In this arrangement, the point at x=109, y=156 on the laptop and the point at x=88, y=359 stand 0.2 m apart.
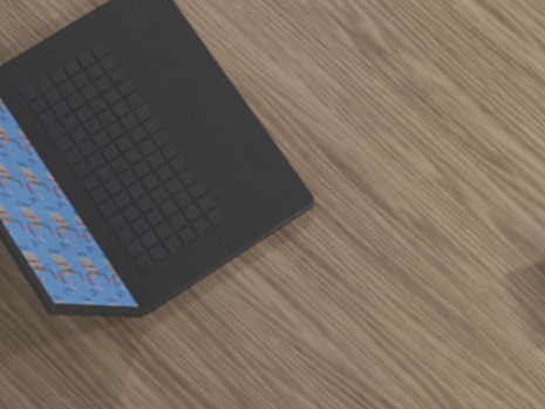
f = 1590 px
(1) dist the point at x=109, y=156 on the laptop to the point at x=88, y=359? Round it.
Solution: It comes to 0.2 m.
